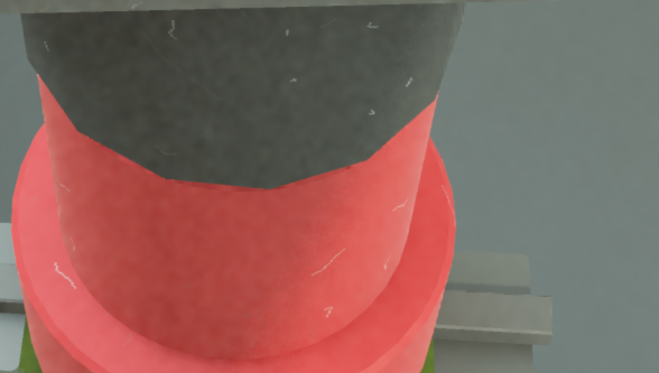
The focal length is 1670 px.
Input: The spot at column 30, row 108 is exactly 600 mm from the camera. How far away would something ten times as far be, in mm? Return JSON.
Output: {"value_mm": 6000}
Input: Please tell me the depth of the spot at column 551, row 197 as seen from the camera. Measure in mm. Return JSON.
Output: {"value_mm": 504}
